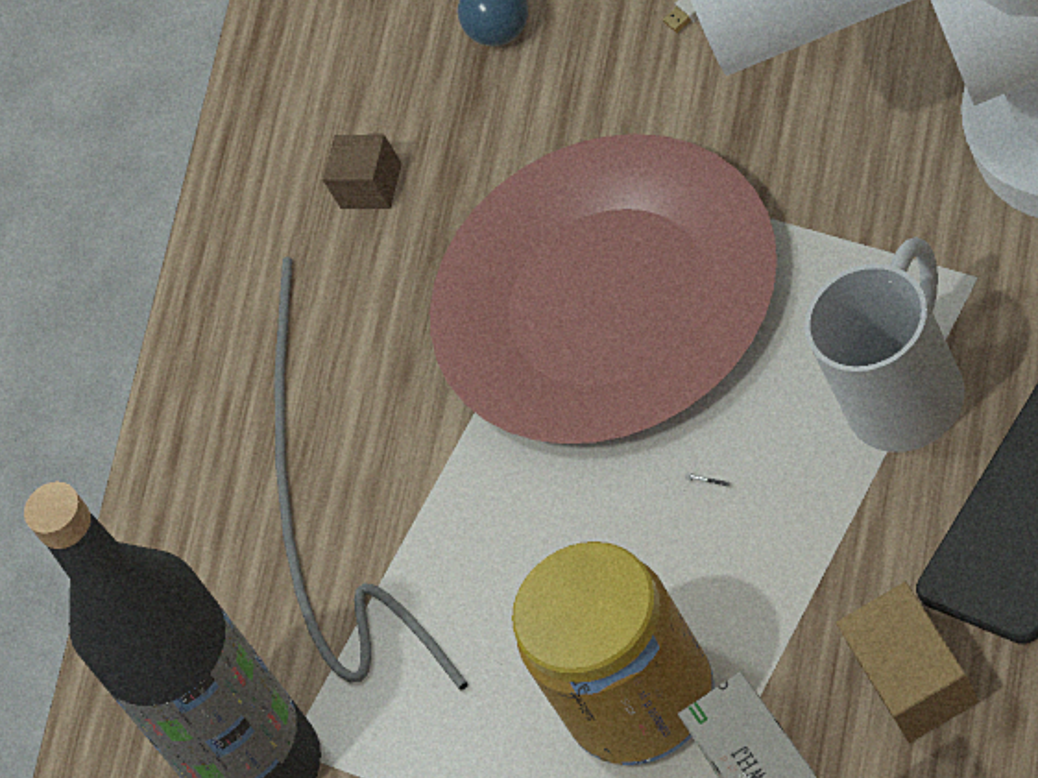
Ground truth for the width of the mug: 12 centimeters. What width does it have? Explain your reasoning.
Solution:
Real span ≈ 12.0 cm, as given
So the width is 12.0 cm.
